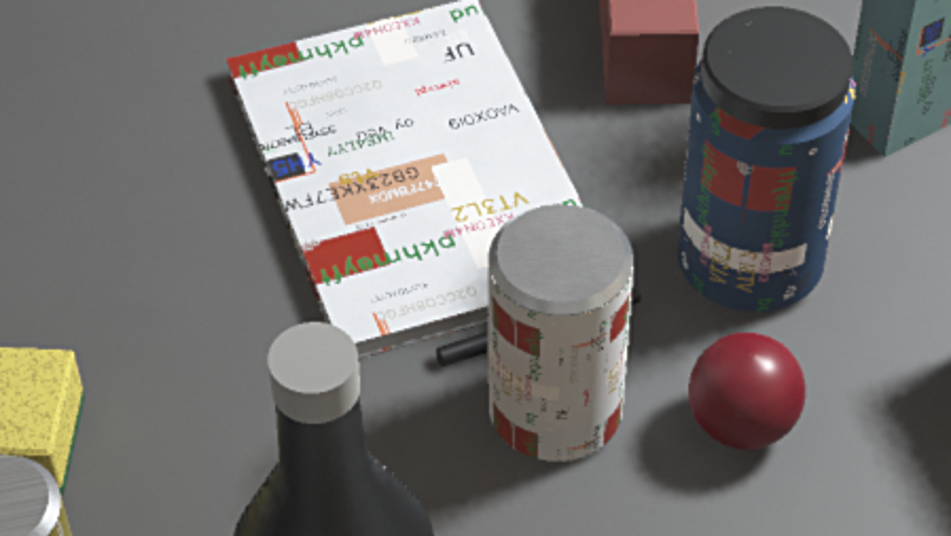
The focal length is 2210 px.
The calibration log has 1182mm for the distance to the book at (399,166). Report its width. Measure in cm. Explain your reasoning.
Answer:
Distance from the camera = 118.2 cm (your figure)
Endpoints: (287, 218), (537, 118)
Apparent span = √((537 - 287)² + (218 - 118)²) = 269 px
True span = distance from the camera × apparent span / focal length = 118.2 × 269 / 2210 = 14.4 cm
